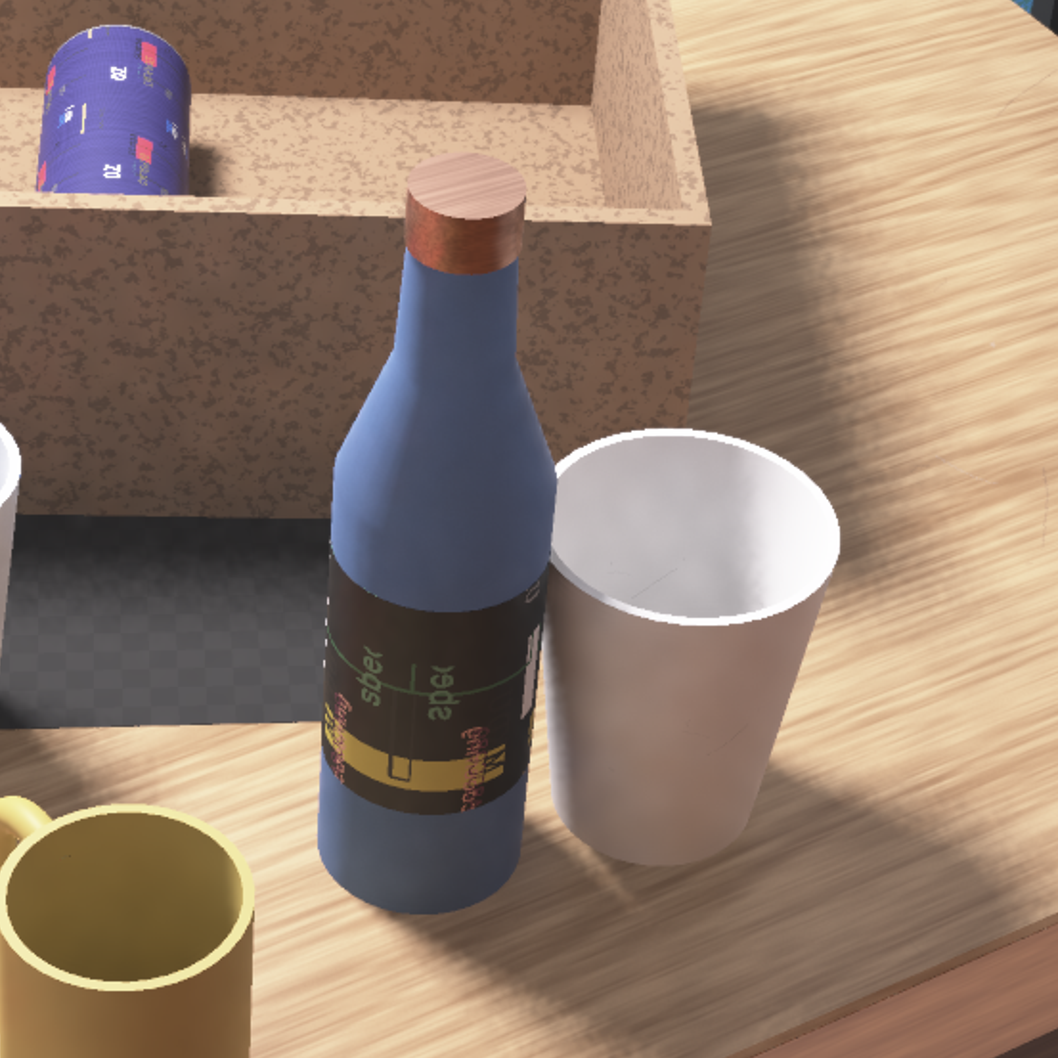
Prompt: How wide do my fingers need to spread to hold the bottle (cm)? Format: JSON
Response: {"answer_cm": 5.8}

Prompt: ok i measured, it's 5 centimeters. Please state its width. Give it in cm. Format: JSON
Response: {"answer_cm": 5}

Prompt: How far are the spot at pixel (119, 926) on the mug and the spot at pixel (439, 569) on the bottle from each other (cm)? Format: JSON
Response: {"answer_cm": 11.2}

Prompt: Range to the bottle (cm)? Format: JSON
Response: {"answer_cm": 75.1}

